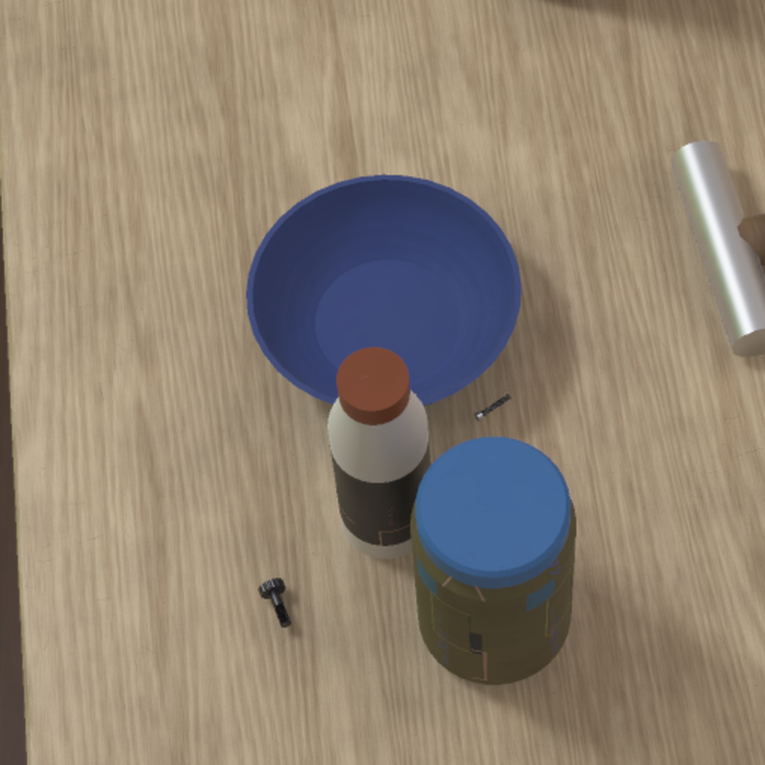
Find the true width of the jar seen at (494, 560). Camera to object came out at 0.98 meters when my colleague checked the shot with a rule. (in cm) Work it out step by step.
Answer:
Depth = 98.0 cm (given)
Opposite edges: (414, 560), (574, 560)
Span in pixels = 574 - 414 = 160 px
Focal length ≈ 2370 px
Real span = depth · span in pixels / focal length = 98.0 · 160 / 2370 = 6.6 cm
